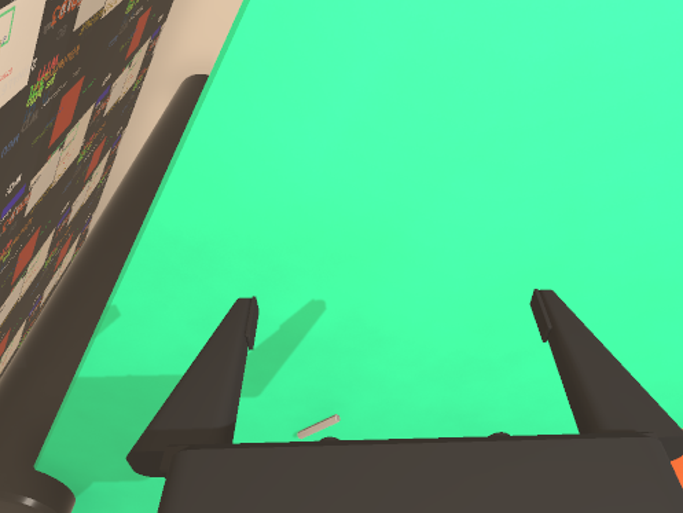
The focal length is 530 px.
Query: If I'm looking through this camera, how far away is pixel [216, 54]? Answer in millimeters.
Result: 832 mm
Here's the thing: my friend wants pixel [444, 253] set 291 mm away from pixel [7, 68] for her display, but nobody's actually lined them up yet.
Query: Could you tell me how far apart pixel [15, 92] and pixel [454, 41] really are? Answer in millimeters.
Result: 299 mm
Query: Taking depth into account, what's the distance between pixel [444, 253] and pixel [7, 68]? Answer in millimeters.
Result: 273 mm
